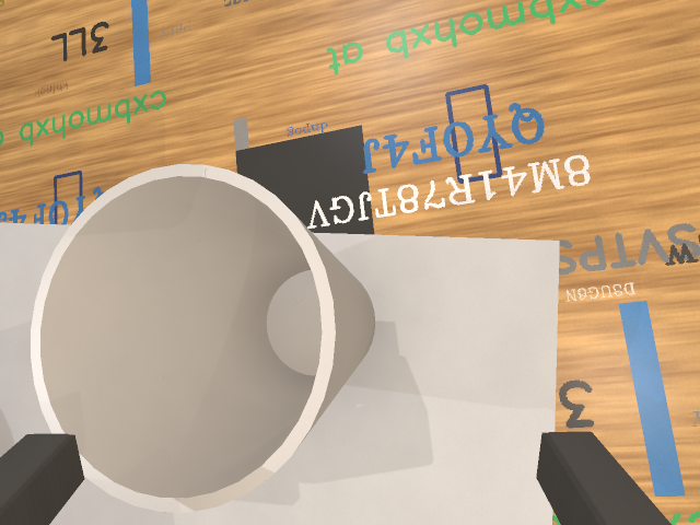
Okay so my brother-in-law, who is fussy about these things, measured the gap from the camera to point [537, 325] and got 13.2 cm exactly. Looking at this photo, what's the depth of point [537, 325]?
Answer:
13.2 cm
